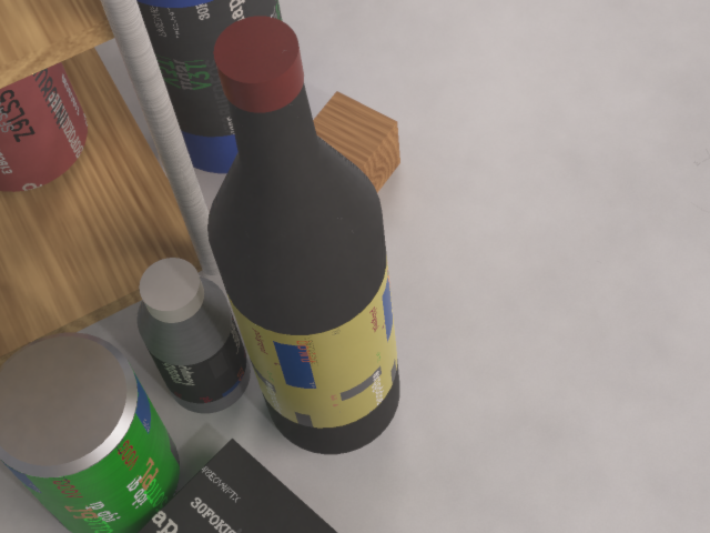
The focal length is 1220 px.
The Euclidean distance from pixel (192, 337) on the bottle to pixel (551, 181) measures 25.7 cm.
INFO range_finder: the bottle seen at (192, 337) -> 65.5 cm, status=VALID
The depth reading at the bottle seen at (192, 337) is 65.5 cm.
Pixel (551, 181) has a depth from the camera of 79.3 cm.
